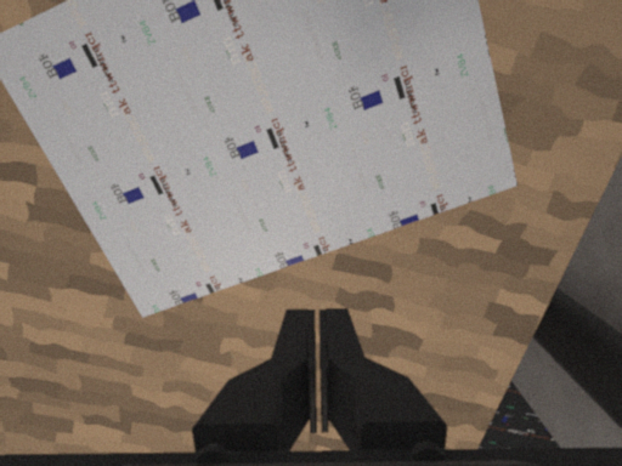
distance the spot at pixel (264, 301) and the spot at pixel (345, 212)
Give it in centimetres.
9.4 centimeters.

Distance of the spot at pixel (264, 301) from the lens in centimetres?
28.4 centimeters.

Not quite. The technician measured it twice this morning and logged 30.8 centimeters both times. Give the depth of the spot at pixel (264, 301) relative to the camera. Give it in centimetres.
30.8 centimeters.

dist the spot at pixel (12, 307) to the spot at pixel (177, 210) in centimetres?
17.5 centimeters.

